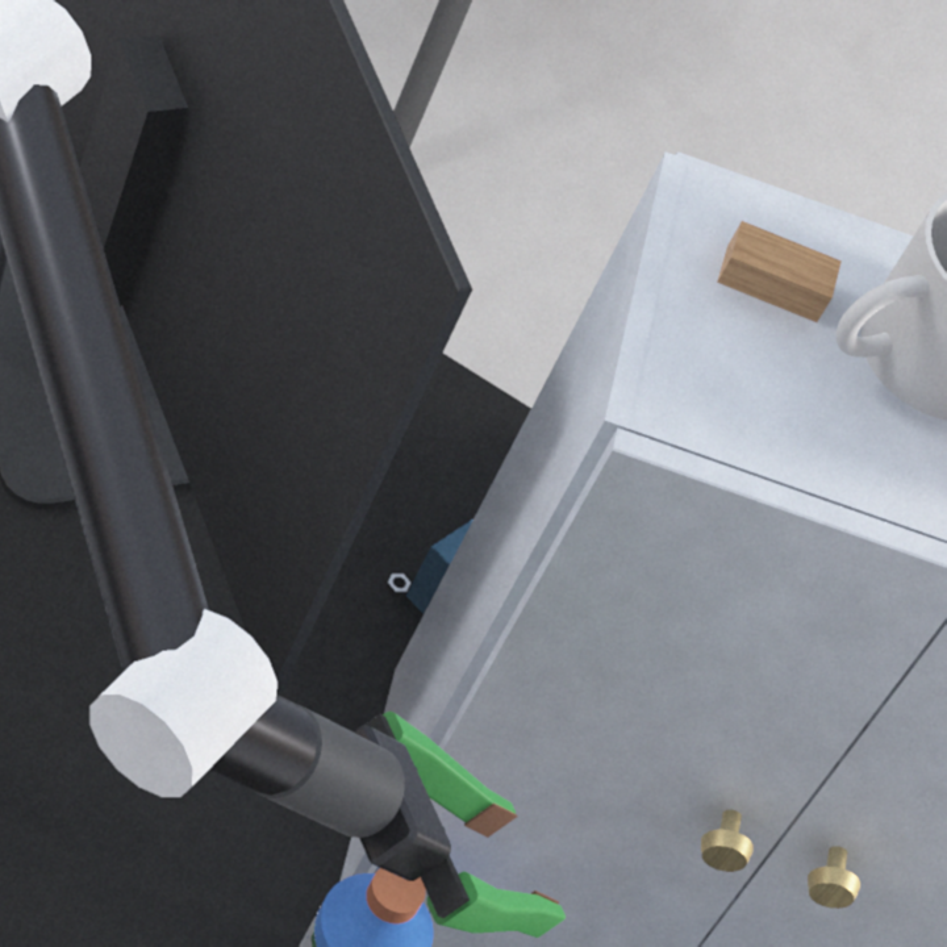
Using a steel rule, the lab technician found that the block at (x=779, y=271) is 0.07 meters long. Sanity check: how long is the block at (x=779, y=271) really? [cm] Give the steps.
Physical size = 7.0 cm, as given
No estimate is needed, so the answer is 7.0 cm.
